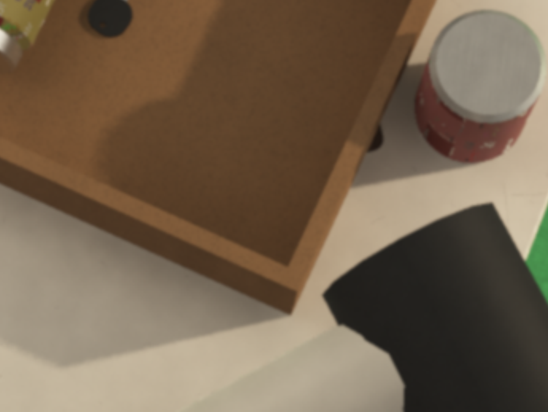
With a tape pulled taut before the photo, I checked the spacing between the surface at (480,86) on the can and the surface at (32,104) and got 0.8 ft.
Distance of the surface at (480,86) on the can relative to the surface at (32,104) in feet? 0.8 ft
